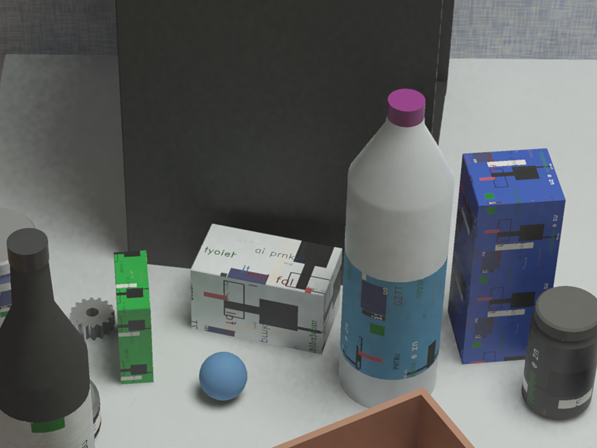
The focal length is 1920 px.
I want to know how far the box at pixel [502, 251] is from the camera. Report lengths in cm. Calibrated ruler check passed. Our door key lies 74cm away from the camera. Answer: Approximately 166cm.
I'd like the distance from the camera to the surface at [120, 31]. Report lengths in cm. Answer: Approximately 167cm.
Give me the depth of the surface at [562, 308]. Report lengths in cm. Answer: Approximately 164cm.
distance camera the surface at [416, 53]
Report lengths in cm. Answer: Approximately 164cm.
